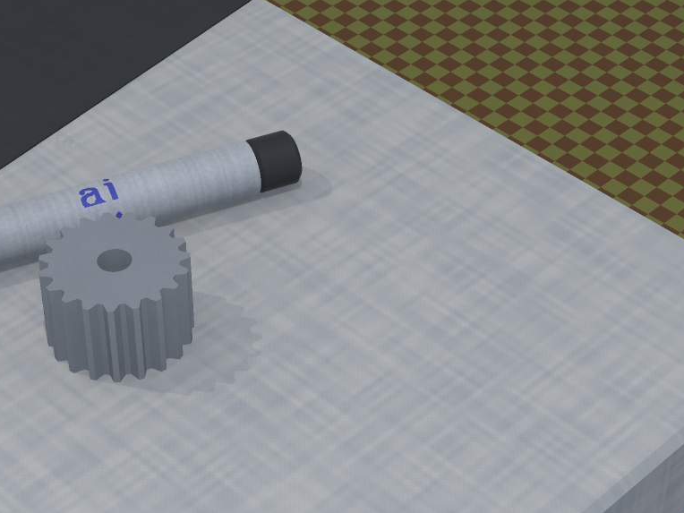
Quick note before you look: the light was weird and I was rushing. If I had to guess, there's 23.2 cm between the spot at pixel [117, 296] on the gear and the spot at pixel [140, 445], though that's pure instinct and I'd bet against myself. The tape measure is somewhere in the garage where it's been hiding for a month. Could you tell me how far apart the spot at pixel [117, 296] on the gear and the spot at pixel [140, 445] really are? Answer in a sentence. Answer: The direct distance between the spot at pixel [117, 296] on the gear and the spot at pixel [140, 445] works out to 3 cm.
